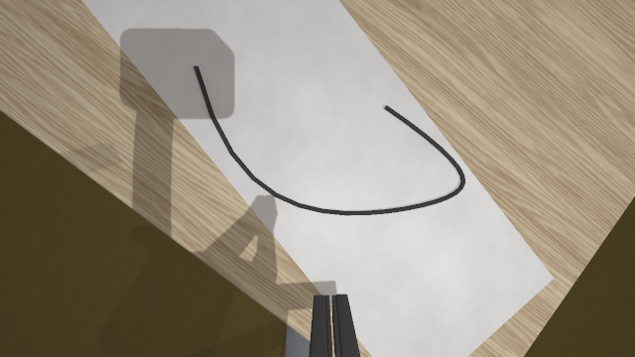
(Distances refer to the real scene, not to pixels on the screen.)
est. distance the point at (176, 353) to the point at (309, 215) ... 47.1 inches
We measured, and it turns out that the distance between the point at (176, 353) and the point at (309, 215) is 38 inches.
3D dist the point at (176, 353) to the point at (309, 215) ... 38 inches
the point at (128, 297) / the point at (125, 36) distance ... 37.2 inches
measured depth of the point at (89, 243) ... 36.4 inches
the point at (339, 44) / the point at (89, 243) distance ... 40.9 inches
